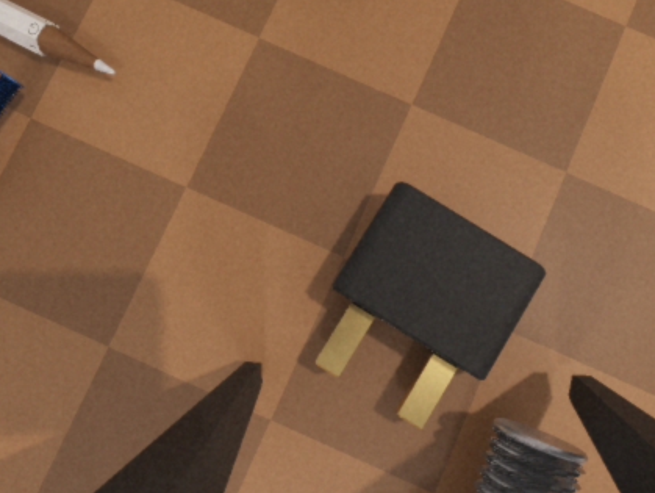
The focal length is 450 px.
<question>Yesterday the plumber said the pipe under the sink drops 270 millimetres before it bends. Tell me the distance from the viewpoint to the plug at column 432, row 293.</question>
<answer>97 millimetres</answer>
